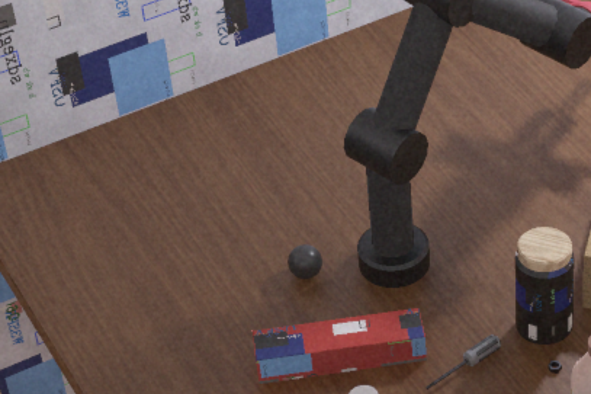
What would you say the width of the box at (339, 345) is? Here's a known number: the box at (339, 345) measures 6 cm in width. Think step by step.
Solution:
Physical span ≈ 6.0 cm (your figure)
Answer: 6.0 cm
